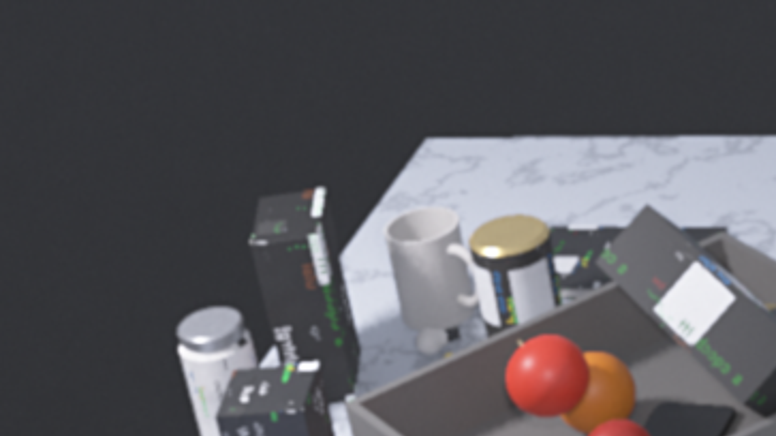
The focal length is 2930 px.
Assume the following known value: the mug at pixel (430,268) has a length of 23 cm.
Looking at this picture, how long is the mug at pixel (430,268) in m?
0.23 m
